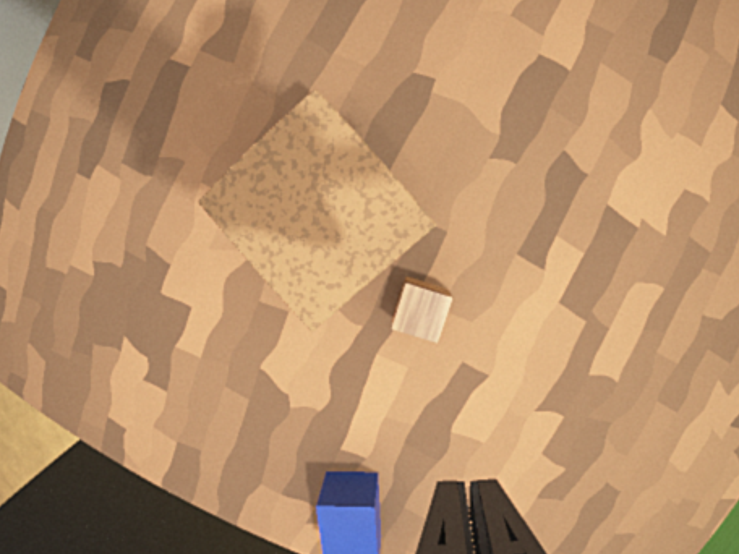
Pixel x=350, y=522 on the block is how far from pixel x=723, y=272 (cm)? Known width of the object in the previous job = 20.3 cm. Roughly 32.3 cm in a straight line.
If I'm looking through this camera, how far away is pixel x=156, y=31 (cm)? It's roughly 29.1 cm from the lens.
